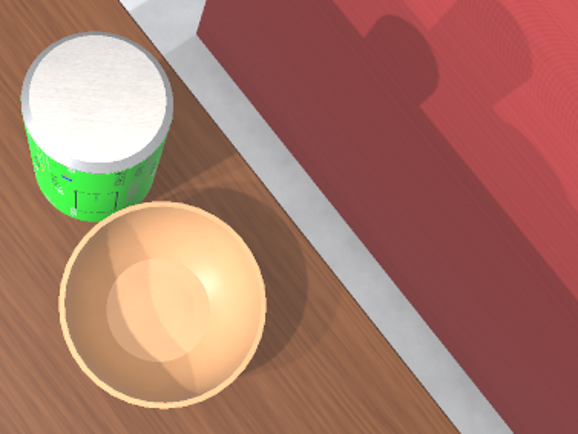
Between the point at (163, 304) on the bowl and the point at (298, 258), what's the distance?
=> 0.092 meters
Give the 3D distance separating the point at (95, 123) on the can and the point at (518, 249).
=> 0.668 meters
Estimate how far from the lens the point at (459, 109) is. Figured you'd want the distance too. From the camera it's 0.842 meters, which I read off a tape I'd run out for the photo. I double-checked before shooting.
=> 0.842 meters
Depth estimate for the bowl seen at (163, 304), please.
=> 0.451 meters
